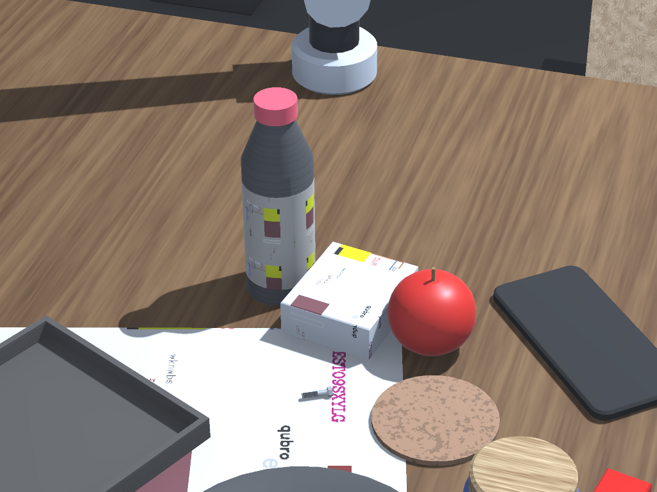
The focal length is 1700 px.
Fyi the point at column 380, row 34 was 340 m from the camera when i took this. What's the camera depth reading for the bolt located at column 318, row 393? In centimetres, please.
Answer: 115.4 cm
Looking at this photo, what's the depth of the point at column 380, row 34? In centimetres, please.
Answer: I think there's been a mix-up: it looks like 343.1 cm, not 340 m.
